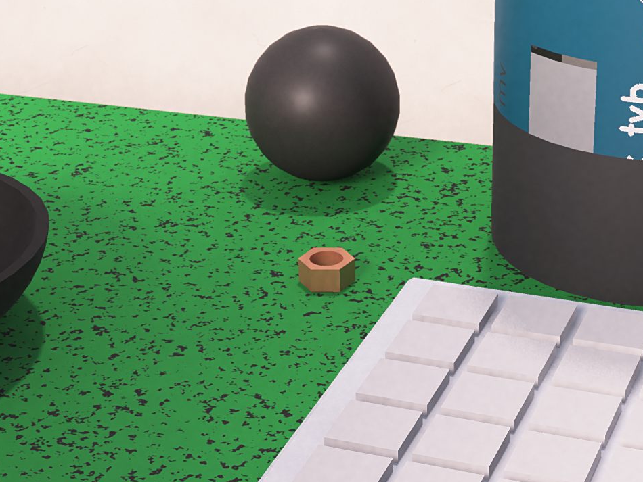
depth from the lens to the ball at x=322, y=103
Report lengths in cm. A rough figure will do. 49
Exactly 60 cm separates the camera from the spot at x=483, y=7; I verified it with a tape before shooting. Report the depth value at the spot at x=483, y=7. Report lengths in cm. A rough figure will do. 60
